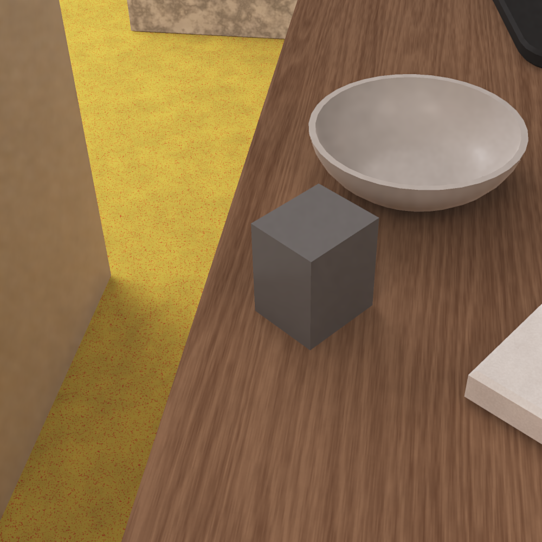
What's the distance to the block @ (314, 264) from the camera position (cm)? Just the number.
29.8
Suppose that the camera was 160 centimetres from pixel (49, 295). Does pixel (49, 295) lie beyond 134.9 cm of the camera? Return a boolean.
True
